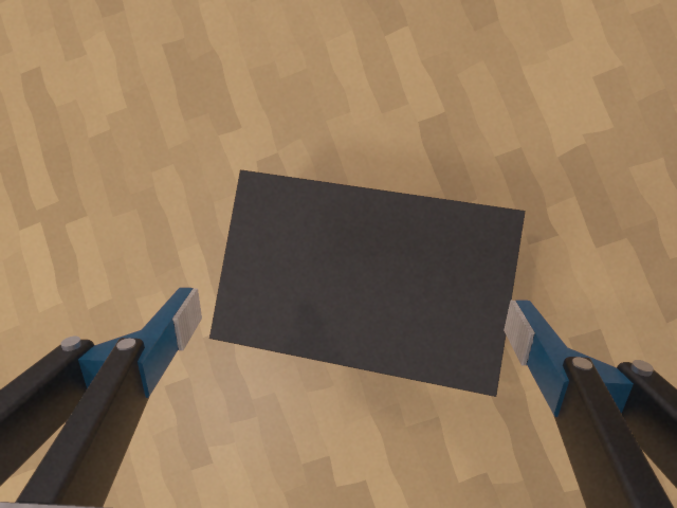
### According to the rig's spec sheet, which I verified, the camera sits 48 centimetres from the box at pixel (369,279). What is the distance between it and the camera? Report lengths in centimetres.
48 centimeters

